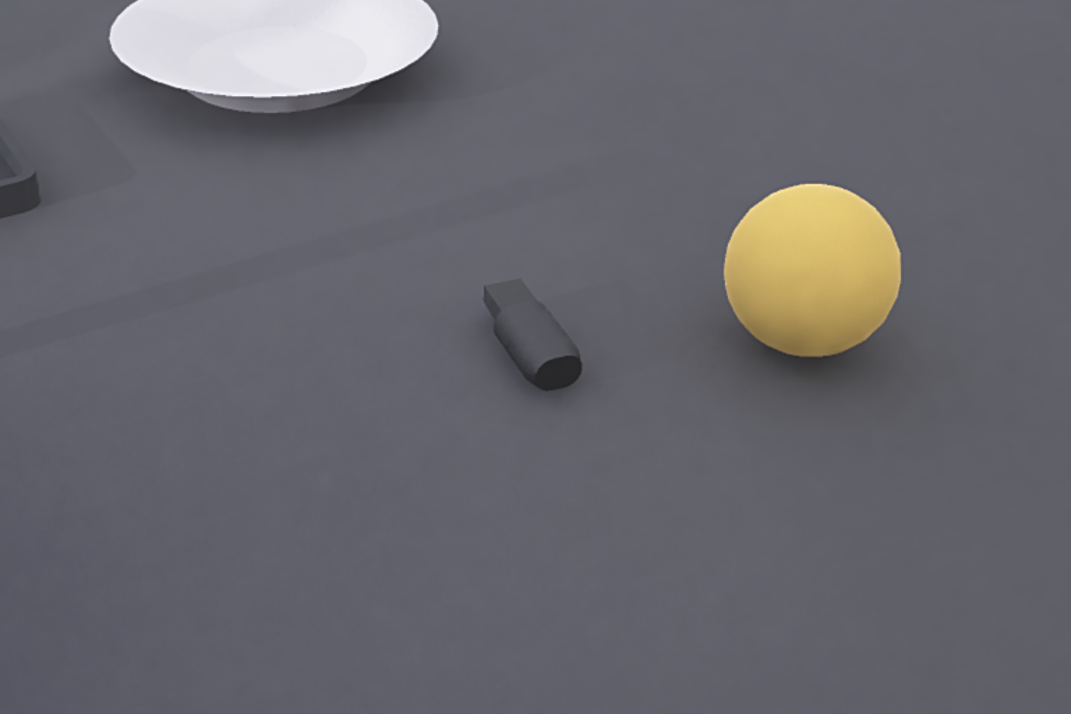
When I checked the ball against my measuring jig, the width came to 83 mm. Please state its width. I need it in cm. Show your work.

Physical span ~ 8.3 cm (your figure)
Answer: 8.3 cm
